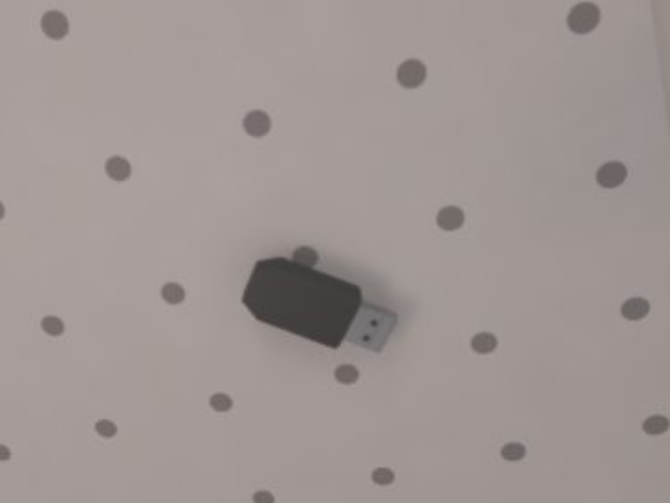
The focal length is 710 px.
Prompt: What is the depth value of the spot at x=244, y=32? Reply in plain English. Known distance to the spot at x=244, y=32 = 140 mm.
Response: The stated value is 140 mm.

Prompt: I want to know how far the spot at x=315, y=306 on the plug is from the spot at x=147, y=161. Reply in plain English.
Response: It comes to 49 mm.

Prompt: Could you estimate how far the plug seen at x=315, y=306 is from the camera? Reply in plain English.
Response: That's 158 mm.

